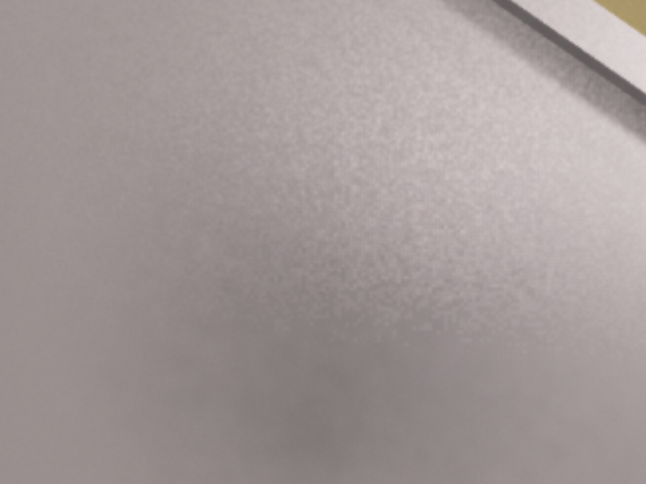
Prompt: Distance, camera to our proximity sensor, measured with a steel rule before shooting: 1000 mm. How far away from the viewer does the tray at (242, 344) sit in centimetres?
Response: Depth: 20 centimeters.

